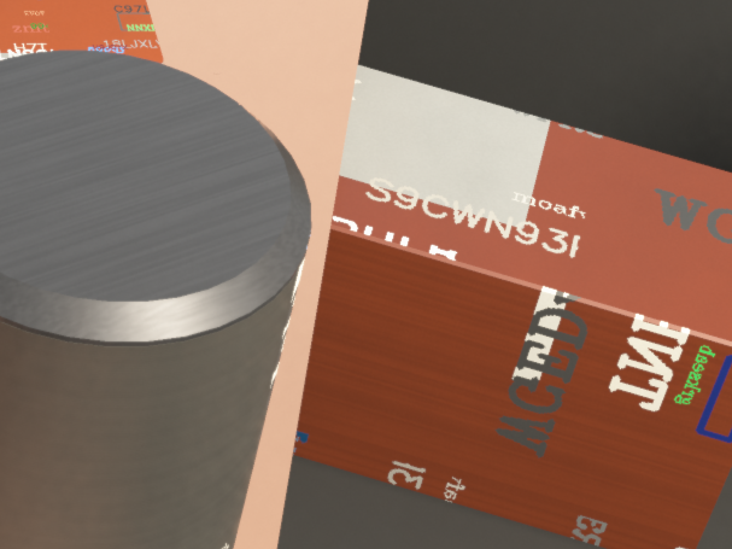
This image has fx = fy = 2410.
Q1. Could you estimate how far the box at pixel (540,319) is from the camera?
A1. ~23.3 in

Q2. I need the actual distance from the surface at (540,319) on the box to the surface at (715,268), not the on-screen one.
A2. ~1.9 in

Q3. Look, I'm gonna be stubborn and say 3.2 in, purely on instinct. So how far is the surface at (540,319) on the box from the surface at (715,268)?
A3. ~1.9 in

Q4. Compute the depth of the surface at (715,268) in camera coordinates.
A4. ~23.7 in

